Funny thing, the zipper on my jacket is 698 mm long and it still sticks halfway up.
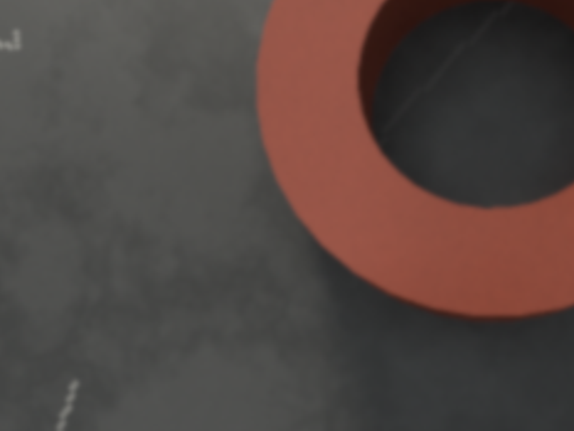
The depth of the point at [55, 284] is 143 mm.
